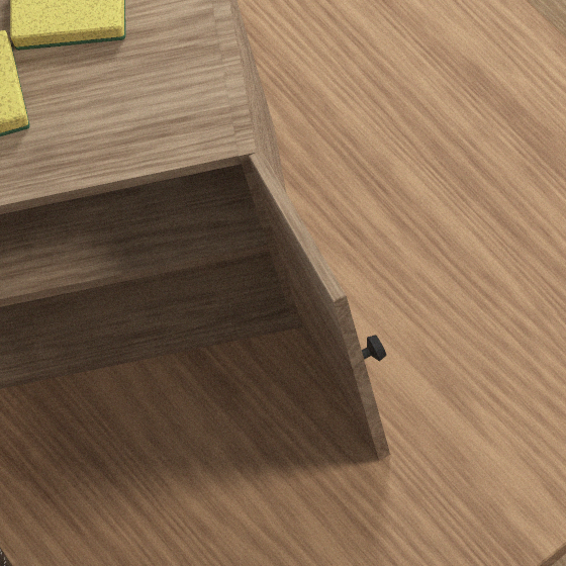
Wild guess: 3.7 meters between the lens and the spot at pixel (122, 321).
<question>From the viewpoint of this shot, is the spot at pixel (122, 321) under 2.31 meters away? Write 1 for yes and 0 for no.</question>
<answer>0</answer>
